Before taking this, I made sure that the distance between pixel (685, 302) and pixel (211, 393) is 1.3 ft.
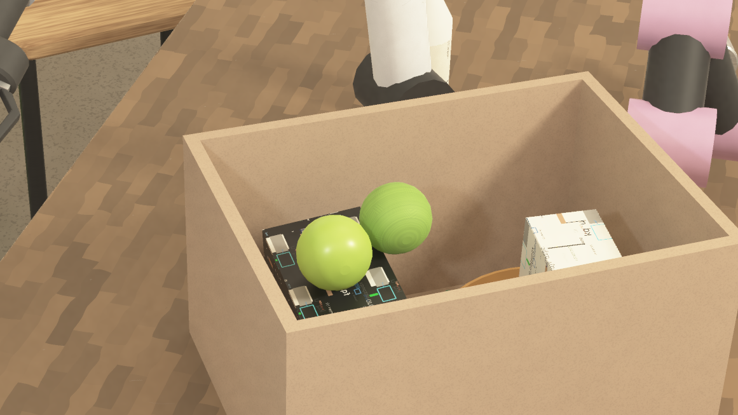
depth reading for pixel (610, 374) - 4.2 ft
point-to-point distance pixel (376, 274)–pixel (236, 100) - 1.7 ft
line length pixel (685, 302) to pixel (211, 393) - 1.3 ft
